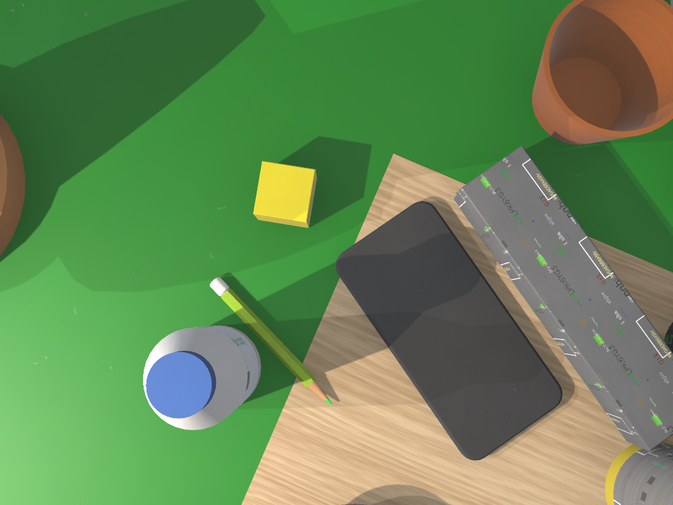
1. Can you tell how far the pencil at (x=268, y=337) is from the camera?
18.9 inches
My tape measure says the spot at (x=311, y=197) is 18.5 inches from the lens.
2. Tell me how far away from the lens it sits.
18.5 inches
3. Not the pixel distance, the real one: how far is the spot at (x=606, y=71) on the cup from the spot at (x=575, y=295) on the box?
5.8 inches
